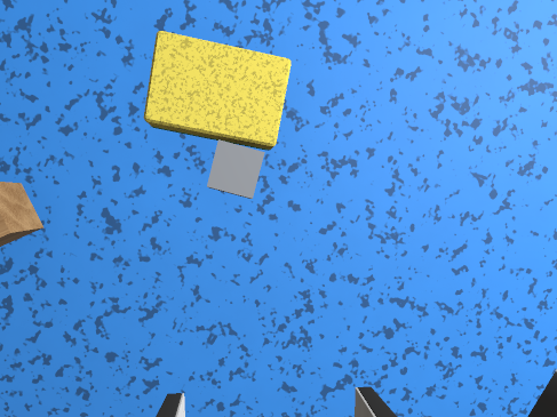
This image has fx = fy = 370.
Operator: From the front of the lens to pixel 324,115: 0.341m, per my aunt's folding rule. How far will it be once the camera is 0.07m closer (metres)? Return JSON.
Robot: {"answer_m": 0.271}
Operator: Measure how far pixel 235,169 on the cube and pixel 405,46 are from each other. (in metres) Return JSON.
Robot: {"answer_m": 0.191}
